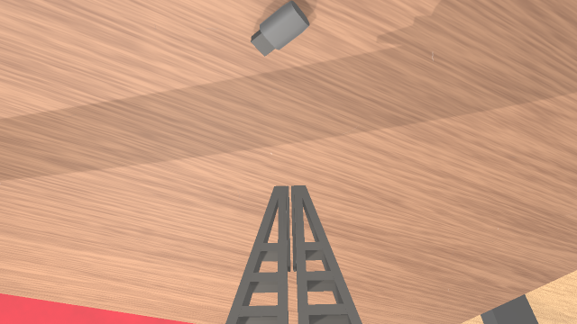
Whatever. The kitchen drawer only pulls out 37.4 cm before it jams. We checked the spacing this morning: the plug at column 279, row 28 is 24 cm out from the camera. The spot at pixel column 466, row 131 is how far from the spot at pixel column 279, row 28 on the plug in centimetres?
It comes to 19.4cm.
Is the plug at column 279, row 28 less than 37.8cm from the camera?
yep
